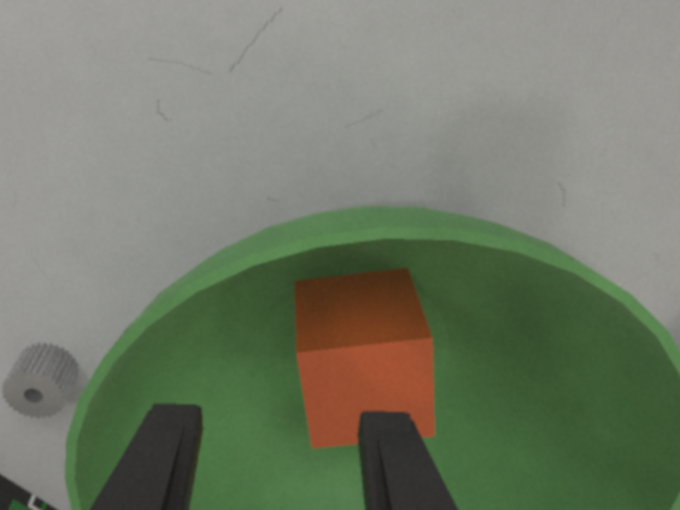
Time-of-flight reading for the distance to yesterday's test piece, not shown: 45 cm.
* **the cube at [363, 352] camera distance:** 19.2 cm
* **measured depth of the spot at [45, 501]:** 28.5 cm
